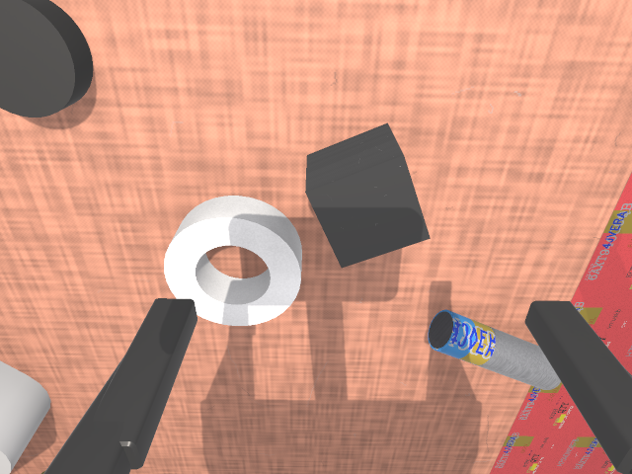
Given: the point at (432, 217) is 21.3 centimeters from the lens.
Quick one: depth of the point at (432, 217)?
21.3 centimeters
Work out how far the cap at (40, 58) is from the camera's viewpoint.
15.7 centimeters
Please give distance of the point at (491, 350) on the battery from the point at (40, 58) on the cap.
25.6 centimeters
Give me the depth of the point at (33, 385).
27.8 centimeters
